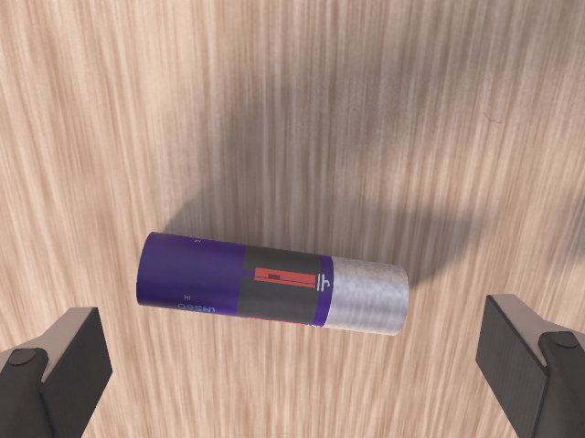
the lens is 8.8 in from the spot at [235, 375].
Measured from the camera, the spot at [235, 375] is 8.8 in away.
